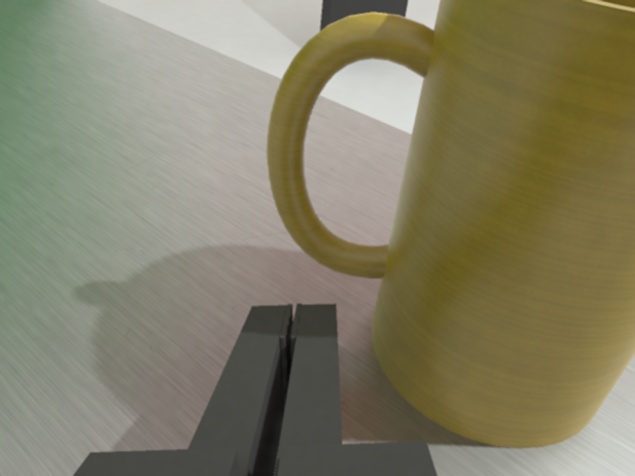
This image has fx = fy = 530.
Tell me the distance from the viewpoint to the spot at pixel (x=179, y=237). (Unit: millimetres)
200
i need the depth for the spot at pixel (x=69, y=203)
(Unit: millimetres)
212
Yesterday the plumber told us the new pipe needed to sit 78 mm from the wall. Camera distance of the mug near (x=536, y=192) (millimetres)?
98
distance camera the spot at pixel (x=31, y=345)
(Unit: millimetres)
155
